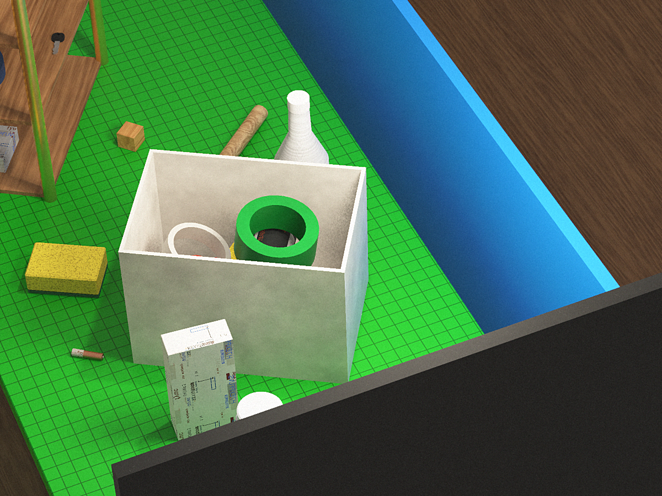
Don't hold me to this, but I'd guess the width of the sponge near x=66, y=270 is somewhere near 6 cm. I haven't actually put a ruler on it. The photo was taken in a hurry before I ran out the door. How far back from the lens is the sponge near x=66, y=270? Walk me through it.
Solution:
Physical size ≈ 7.4 cm
Opposite edges: (64, 295), (68, 245)
Size in the image = √((68 − 64)² + (295 − 245)²) = 50 px
Focal length ≈ 2190 px
Depth = focal length × physical size / size in the image = 2190 × 7.4 / 50 = 324.1 cm
